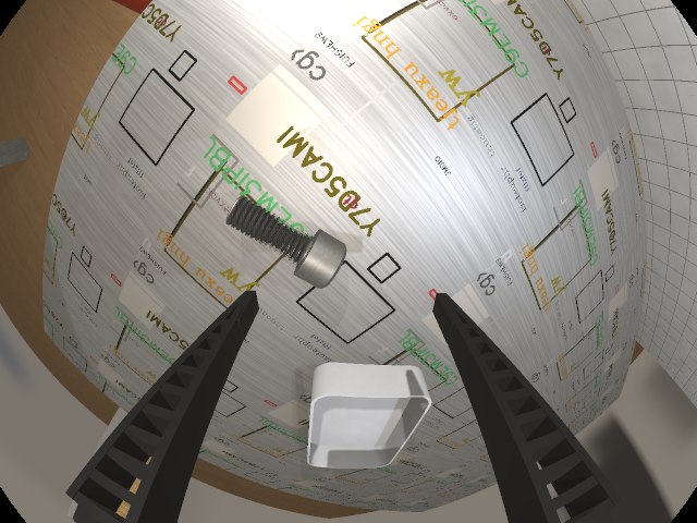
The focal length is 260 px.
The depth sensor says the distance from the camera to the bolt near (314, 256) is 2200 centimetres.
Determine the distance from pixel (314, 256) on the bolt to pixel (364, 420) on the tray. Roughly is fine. roughly 21 centimetres
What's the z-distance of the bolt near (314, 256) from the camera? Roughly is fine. It looks closer to 14 centimetres, so I'd double-check that 2200 centimetres.
